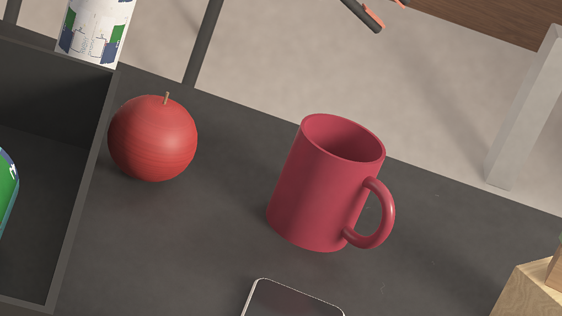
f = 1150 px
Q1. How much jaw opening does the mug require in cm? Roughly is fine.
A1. 9 cm

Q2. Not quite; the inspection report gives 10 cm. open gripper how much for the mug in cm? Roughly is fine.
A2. 10 cm

